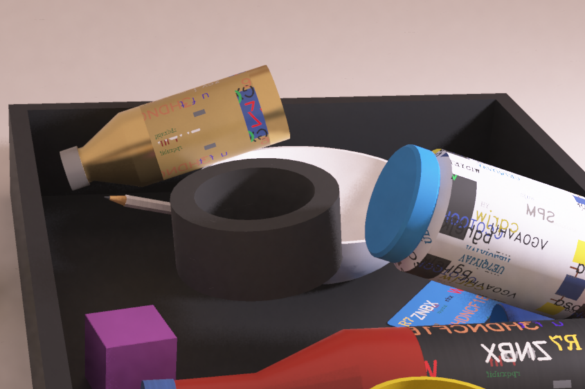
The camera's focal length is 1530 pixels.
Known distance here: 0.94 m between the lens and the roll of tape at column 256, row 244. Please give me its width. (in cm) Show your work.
Distance ≈ 94.0 cm (given)
Edges: (173, 236), (340, 222)
Size in the image = sqrt((340 - 173)^2 + (236 - 222)^2) = 168 px
True size = distance * size in the image / focal length = 94.0 * 168 / 1530 = 10.3 cm
